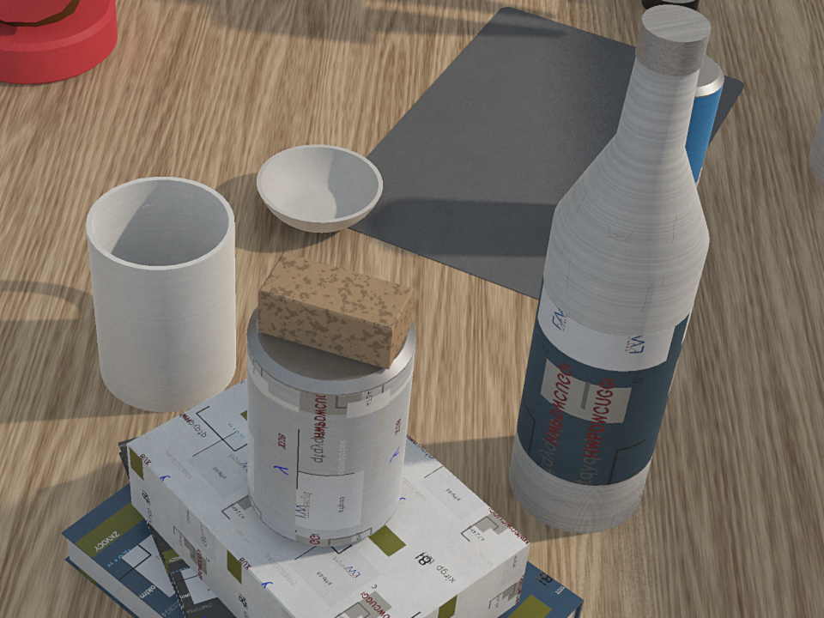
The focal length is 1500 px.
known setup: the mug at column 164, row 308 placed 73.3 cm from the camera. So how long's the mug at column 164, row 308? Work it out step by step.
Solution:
Depth = 73.3 cm (as stated)
Edges: (158, 176), (166, 411)
Apparent span = sqrt((166 - 158)^2 + (411 - 176)^2) = 235 px
True span = depth * apparent span / focal length = 73.3 * 235 / 1500 = 11.5 cm
